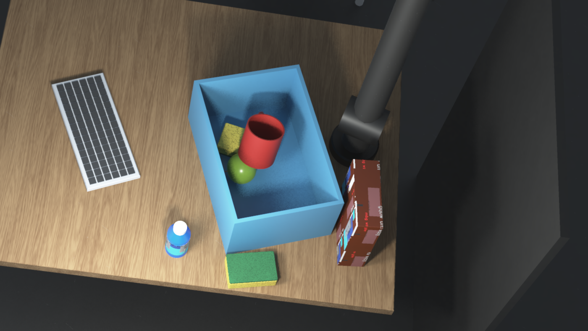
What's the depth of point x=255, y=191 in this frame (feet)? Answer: Approx. 10 ft.
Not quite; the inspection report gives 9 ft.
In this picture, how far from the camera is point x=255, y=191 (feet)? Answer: 9 ft.
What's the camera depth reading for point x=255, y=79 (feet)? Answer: Approx. 9 ft.
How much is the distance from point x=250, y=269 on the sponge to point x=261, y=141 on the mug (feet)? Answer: Approx. 1 ft.
